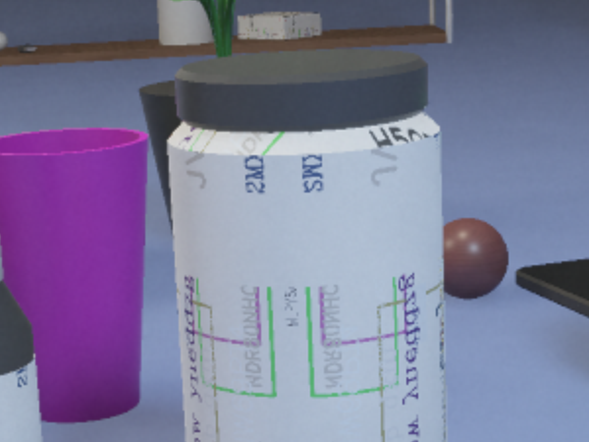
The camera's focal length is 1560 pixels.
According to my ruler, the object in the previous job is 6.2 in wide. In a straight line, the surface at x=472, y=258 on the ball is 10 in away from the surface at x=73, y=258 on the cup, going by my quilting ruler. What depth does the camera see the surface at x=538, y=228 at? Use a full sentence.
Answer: The surface at x=538, y=228 is at a depth of 39.8 in.
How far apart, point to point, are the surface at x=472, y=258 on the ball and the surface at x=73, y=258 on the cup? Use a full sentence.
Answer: The segment joining the surface at x=472, y=258 on the ball and the surface at x=73, y=258 on the cup has a length of 10 in.
